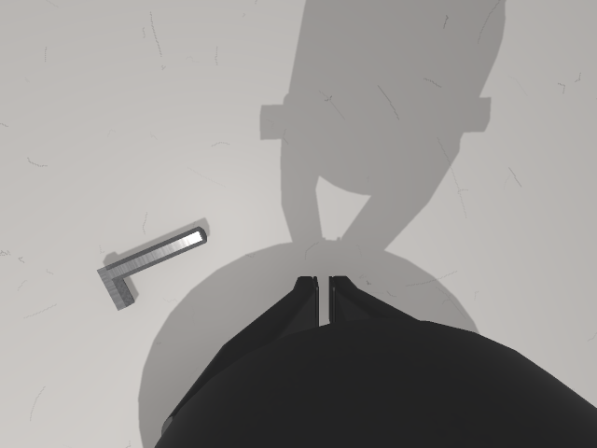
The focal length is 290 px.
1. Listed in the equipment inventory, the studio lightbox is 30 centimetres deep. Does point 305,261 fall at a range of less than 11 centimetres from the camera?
No
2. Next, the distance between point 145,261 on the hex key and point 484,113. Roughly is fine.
About 17 centimetres apart.
